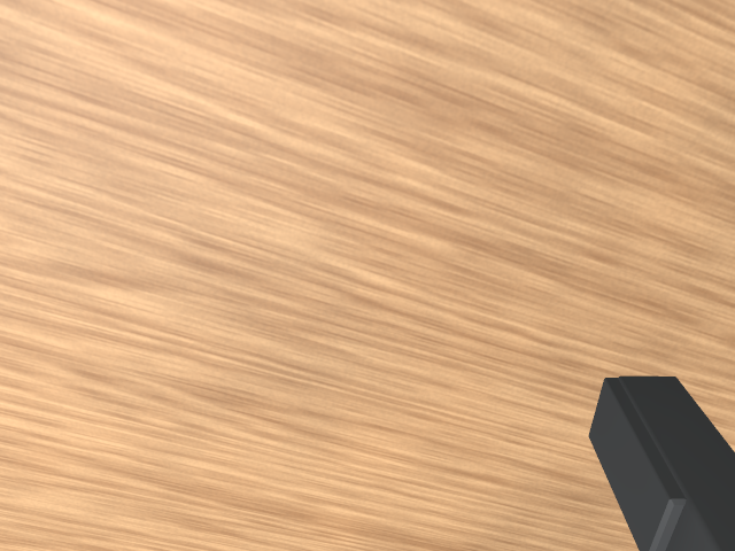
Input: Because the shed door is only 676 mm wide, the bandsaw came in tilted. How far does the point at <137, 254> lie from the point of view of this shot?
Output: I'd estimate 116 mm.
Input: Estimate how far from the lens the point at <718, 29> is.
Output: It's 96 mm away.
